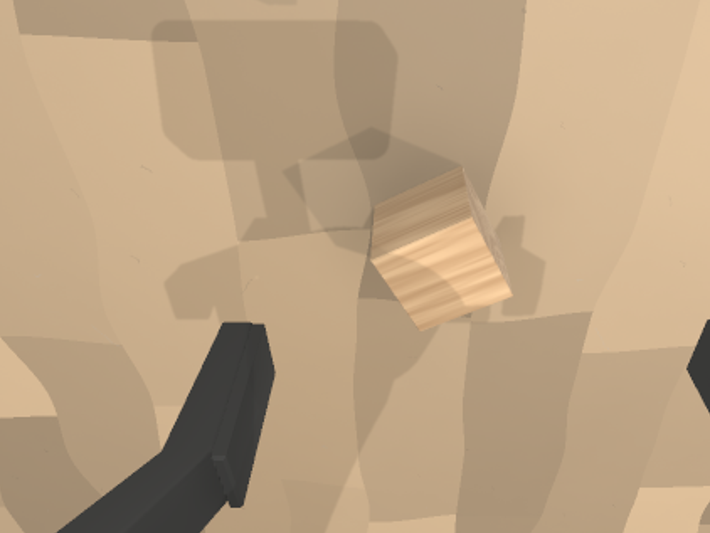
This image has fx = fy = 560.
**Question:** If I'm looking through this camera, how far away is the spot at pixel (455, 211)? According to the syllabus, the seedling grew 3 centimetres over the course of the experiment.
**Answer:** approx. 18.1 centimetres

